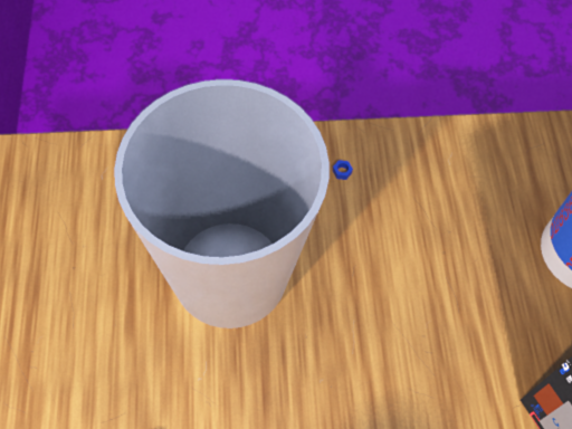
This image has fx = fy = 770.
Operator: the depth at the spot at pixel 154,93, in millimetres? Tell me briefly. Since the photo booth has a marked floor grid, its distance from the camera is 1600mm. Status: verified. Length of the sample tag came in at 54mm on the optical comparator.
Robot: 1600mm.
